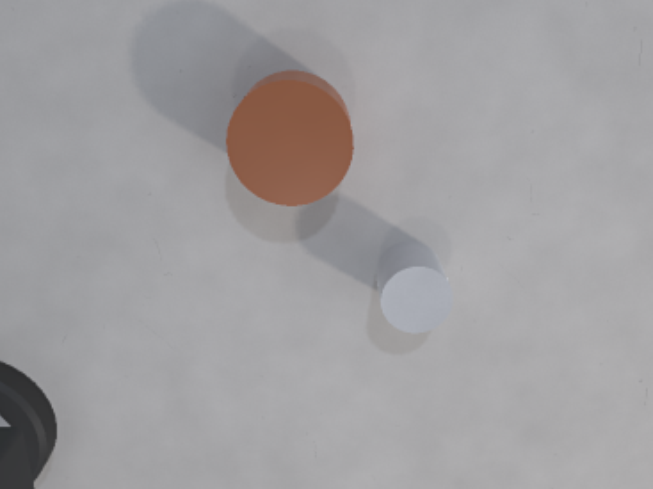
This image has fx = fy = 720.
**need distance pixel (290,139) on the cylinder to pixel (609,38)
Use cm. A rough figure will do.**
17

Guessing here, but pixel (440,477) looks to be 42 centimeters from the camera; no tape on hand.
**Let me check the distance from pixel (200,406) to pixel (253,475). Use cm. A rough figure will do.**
6

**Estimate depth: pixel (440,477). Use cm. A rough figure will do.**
45

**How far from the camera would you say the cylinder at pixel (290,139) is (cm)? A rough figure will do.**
34

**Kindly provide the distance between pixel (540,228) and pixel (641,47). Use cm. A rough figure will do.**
11

